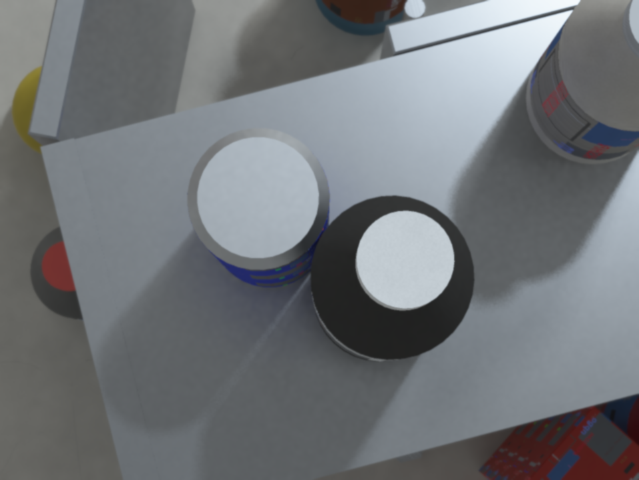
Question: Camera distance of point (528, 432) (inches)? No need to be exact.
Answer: Approx. 42 inches.

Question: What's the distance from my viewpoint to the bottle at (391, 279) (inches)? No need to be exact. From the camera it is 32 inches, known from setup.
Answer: 32 inches.

